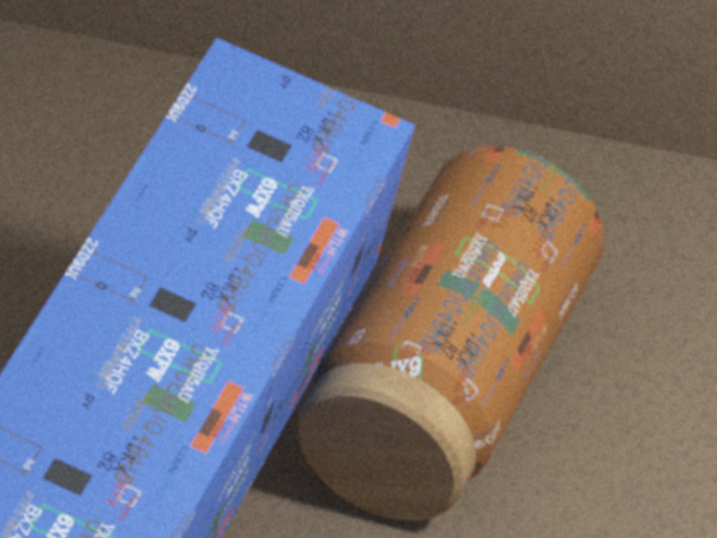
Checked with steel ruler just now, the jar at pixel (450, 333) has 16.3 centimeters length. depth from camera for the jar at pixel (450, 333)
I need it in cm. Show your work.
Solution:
Real span: about 16.3 cm (from the question)
Edges: (352, 503), (544, 160)
Span in the image = sqrt((544 - 352)^2 + (503 - 160)^2) = 393 px
Focal length: about 3100 px
Depth = focal length * real span / span in the image = 3100 * 16.3 / 393 = 128.6 cm
